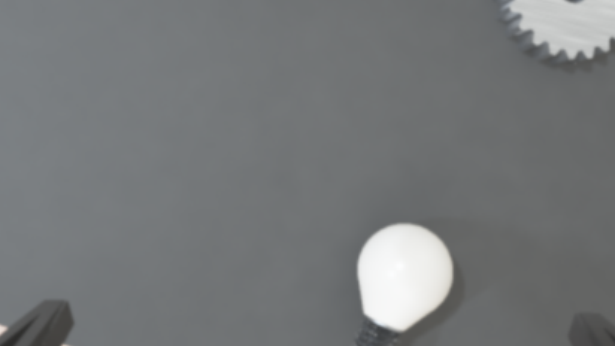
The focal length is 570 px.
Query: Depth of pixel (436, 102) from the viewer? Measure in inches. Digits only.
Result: 8.2
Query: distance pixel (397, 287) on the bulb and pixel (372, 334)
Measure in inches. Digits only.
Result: 0.8
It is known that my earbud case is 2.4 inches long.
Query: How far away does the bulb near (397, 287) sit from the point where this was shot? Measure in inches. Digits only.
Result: 6.8
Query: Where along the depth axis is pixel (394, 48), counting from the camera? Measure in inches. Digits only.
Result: 8.1
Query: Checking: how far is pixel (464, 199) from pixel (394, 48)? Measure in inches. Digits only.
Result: 2.4
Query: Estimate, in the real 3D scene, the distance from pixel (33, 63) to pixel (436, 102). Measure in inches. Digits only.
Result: 5.4
